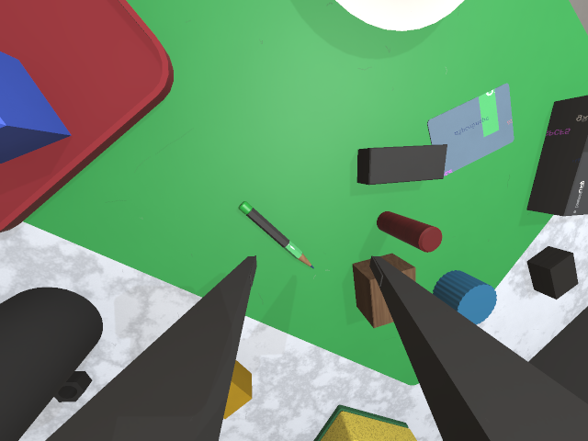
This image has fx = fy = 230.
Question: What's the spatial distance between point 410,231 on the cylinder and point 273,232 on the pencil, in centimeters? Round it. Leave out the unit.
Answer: 10

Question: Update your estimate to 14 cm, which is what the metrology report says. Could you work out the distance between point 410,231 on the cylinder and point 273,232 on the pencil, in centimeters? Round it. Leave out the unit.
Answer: 14

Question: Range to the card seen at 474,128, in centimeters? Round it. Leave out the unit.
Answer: 28

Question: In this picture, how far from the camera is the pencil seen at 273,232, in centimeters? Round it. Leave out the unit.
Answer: 25

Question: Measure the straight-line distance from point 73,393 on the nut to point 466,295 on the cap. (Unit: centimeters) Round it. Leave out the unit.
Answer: 47

